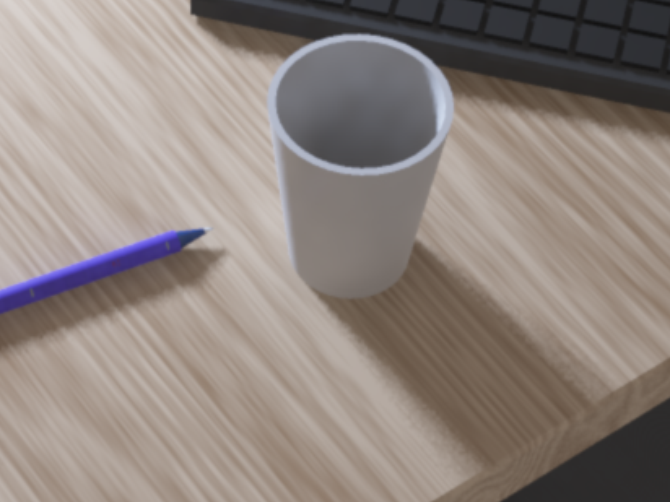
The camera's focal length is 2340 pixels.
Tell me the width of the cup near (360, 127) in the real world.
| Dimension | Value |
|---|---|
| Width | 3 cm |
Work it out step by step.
Actual span ≈ 3.0 cm (your figure)
No estimate is needed, so the answer is 3.0 cm.
